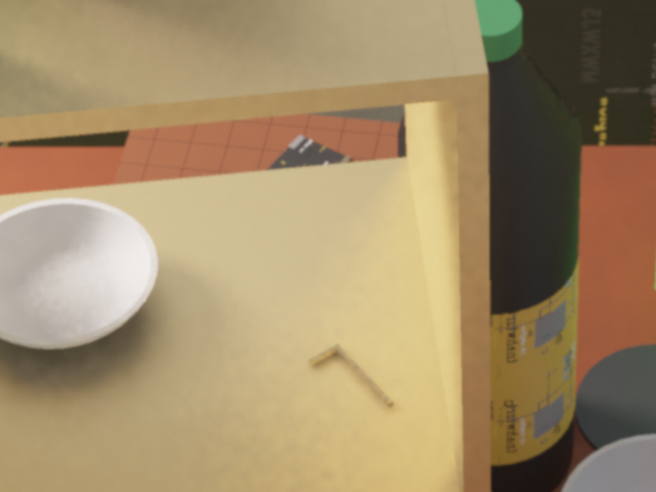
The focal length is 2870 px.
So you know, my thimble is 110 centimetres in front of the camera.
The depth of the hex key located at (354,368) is 123.4 centimetres.
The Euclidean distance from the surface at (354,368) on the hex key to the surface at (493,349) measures 19 centimetres.
